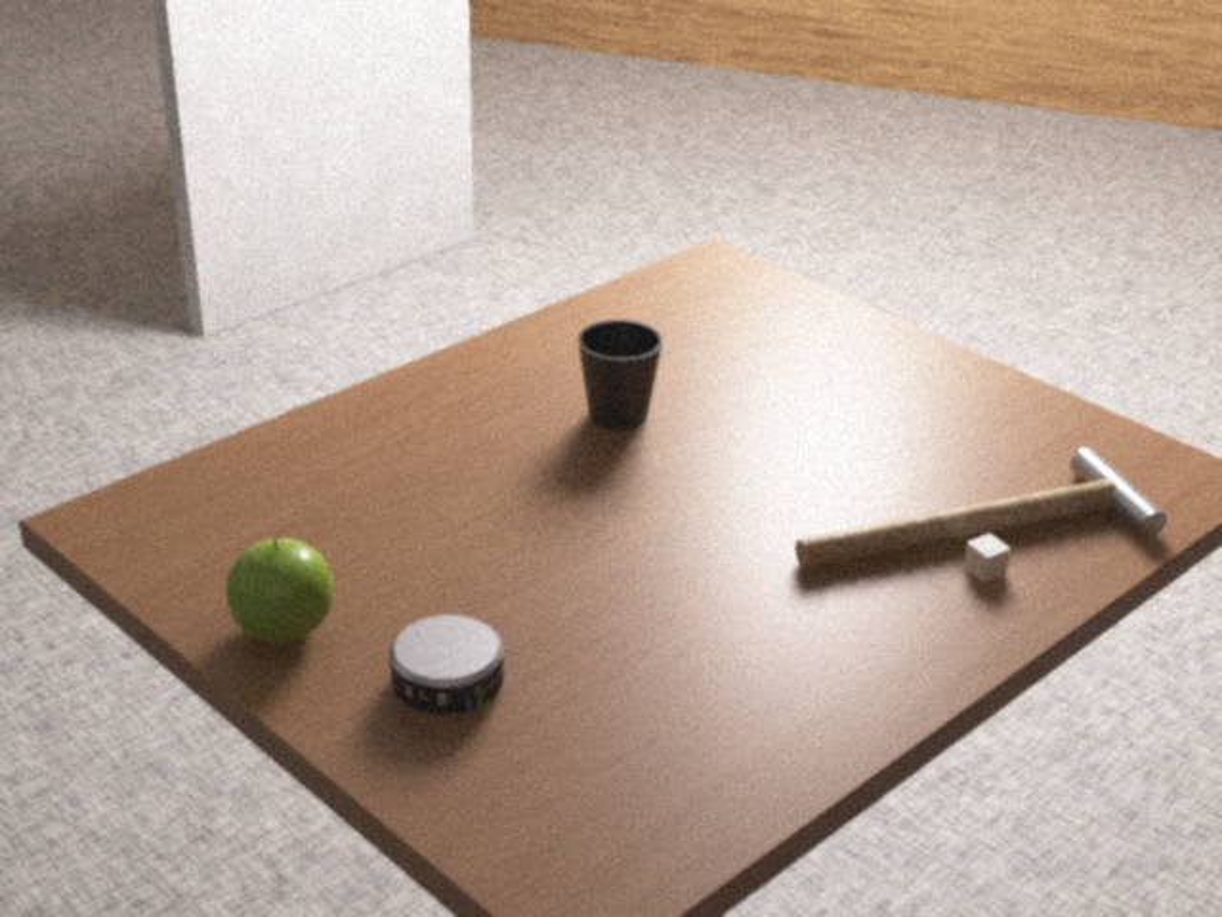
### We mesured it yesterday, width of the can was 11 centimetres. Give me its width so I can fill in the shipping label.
The can has a width of 11 centimetres.

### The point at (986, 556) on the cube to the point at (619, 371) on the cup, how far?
The direct distance between the point at (986, 556) on the cube and the point at (619, 371) on the cup works out to 50 centimetres.

